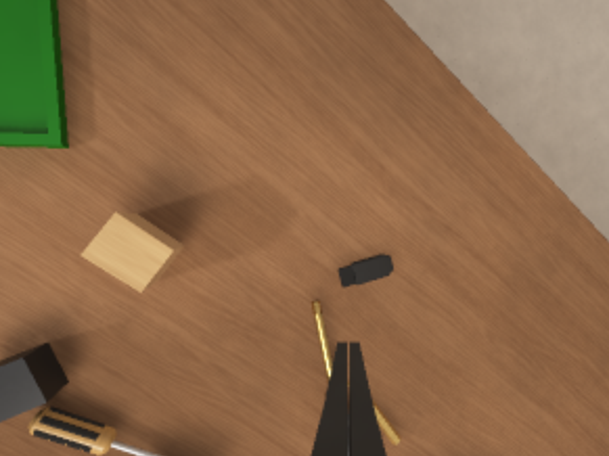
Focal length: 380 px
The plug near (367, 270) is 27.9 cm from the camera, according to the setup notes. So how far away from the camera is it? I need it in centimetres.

27.9

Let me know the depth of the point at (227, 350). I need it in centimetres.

27.1

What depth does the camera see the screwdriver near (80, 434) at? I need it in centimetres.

24.3

